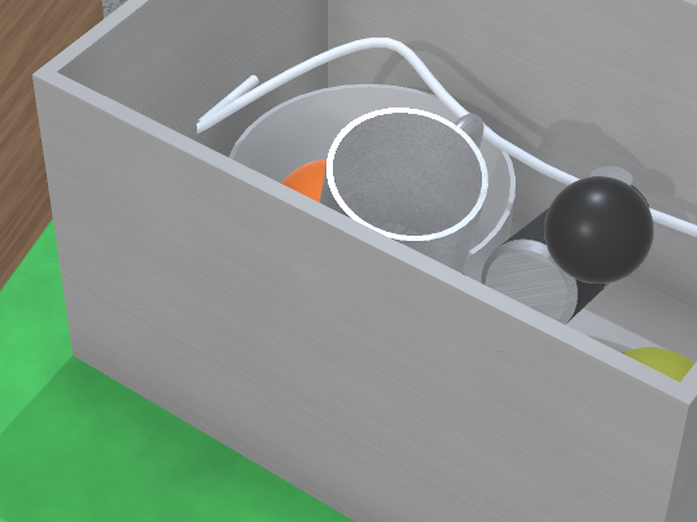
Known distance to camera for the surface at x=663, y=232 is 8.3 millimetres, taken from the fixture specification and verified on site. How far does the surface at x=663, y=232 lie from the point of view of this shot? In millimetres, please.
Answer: 8.3 millimetres can't be right. It looks like about 1107 millimetres.
